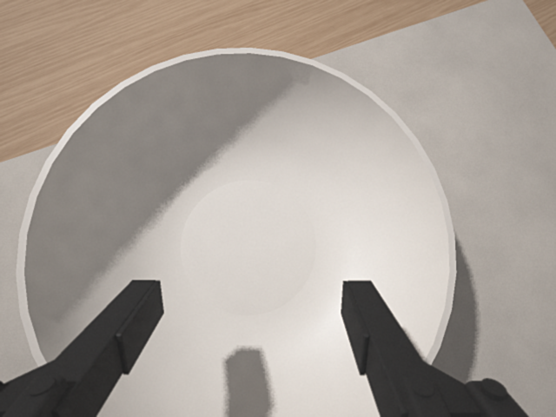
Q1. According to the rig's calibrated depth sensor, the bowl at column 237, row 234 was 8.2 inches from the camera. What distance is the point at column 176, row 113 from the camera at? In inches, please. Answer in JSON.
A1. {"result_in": 7.8}

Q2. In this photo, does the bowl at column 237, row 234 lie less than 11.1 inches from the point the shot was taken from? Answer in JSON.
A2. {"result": true}

